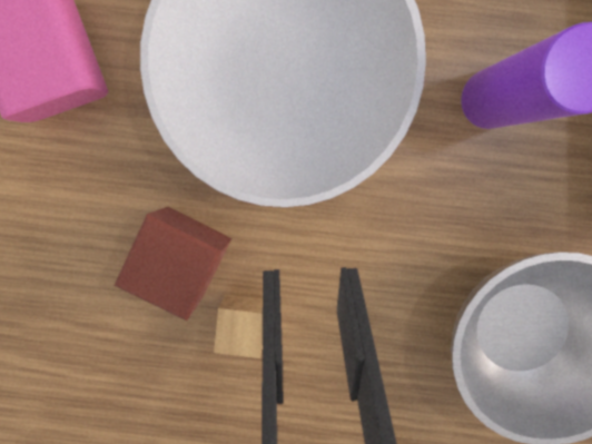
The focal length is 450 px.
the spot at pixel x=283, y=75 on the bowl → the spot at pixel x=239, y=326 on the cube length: 109 millimetres
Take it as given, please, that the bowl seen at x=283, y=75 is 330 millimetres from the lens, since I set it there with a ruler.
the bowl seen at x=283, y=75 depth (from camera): 330 millimetres
